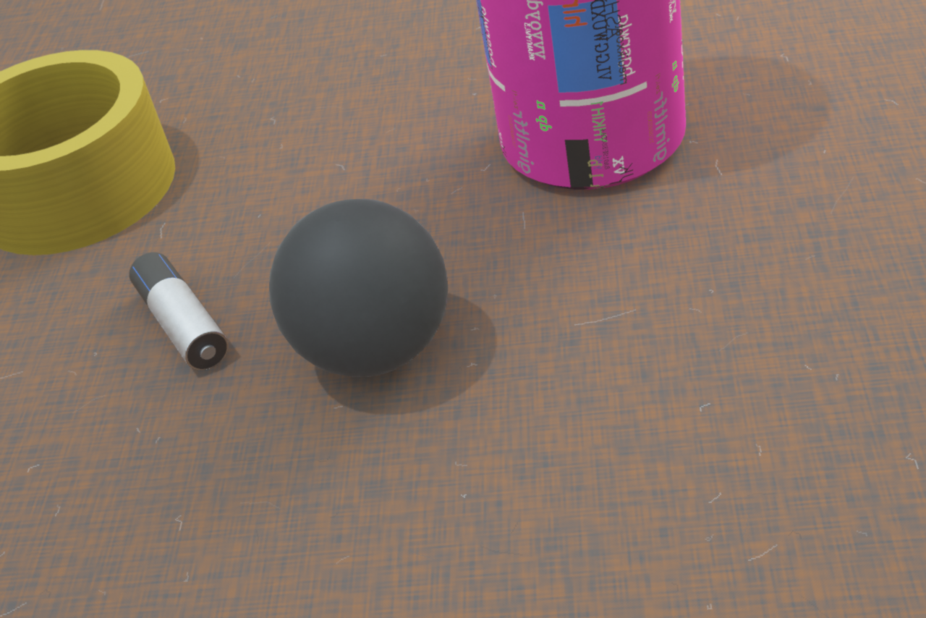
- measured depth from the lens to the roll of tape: 553 mm.
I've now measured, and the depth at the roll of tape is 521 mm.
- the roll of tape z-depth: 521 mm.
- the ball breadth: 61 mm.
